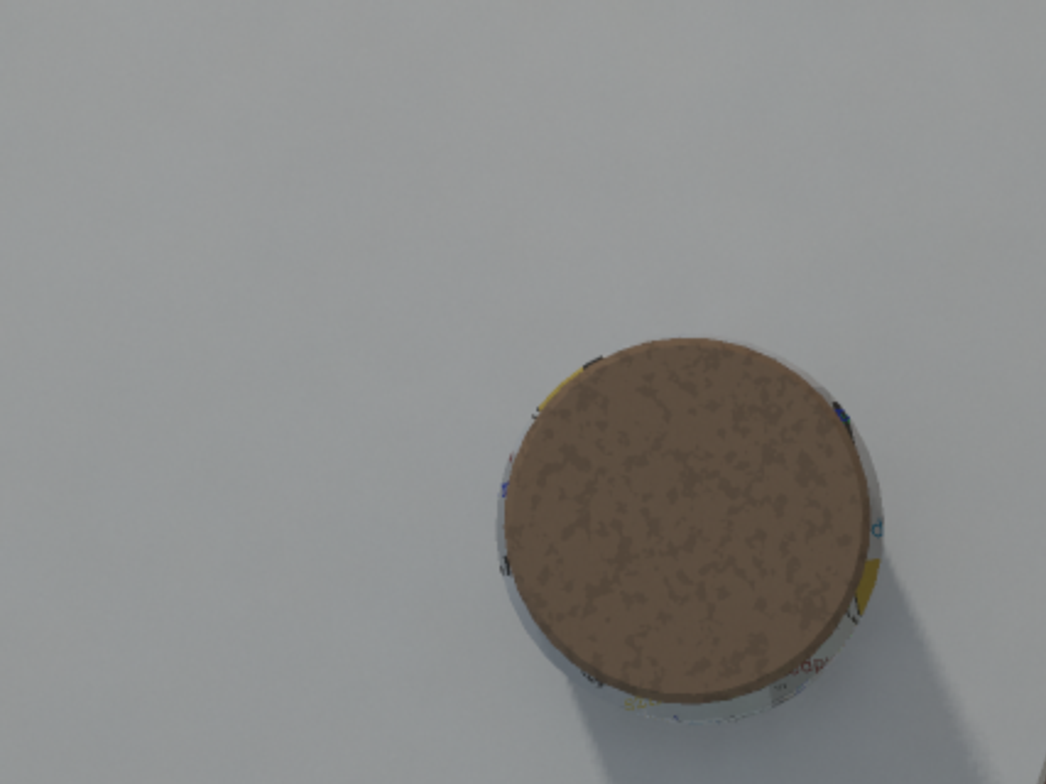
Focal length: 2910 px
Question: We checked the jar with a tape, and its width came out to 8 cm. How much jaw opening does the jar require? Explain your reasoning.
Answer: True size ≈ 8.0 cm (as stated)
Answer: 8.0 cm
